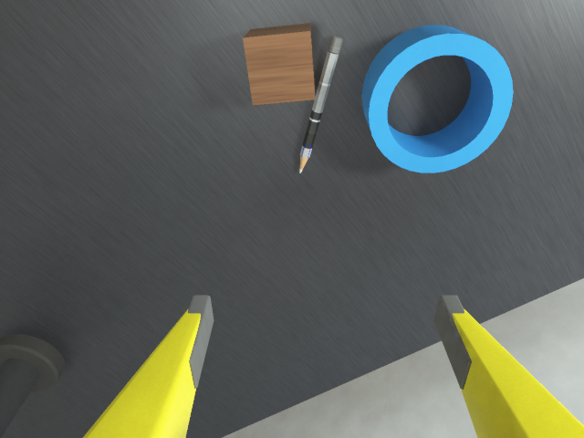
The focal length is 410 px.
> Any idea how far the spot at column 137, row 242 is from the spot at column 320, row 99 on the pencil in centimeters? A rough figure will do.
24 cm
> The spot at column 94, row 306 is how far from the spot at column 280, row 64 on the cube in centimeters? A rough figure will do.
37 cm
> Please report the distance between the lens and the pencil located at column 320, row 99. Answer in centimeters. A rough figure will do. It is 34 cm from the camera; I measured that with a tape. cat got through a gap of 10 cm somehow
34 cm
